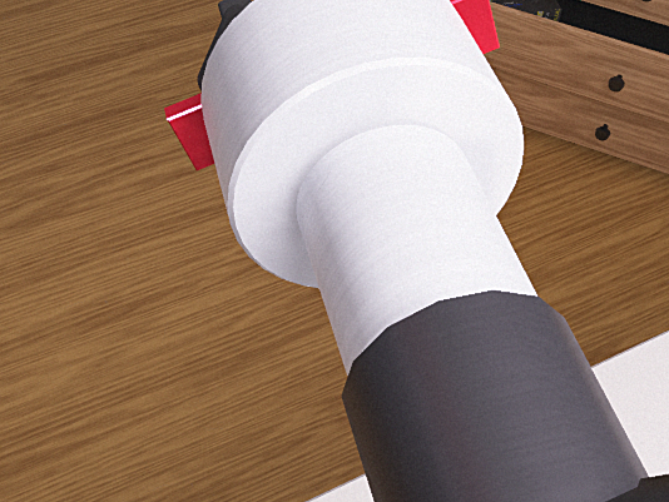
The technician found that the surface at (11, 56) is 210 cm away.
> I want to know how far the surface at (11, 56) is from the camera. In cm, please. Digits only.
210
